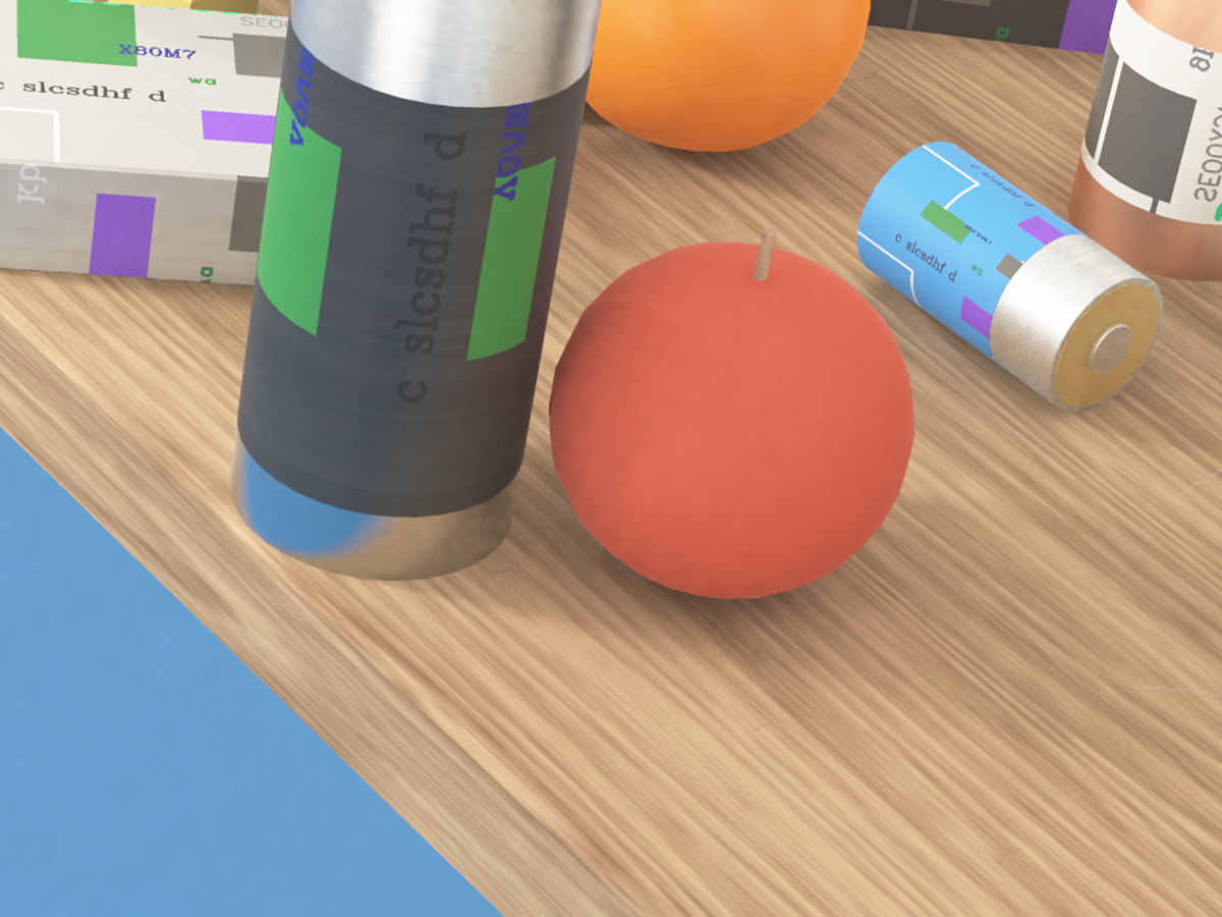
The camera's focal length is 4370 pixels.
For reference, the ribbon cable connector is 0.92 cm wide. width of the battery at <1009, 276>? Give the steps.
Depth ~ 92.6 cm
Edge pixels: (964, 339), (1053, 213)
Apparent size = sqrt((1053 - 964)**2 + (339 - 213)**2) = 154 px
Physical size = depth * apparent size / focal length = 92.6 * 154 / 4370 = 3.3 cm
